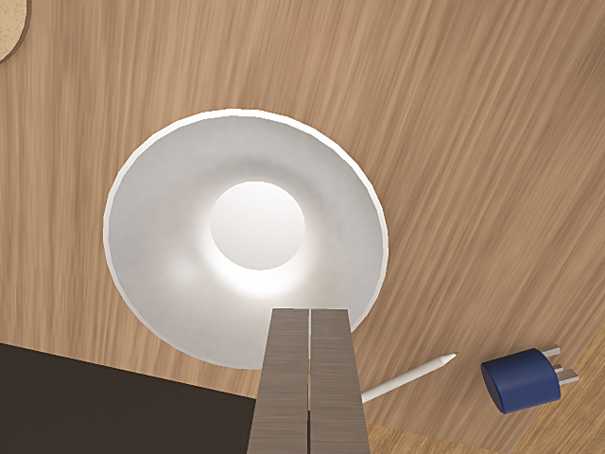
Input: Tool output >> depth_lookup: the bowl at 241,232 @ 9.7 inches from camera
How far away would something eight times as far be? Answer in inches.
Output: 77.6 inches
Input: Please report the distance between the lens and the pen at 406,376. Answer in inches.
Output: 11.4 inches
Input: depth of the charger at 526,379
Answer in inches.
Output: 10.2 inches
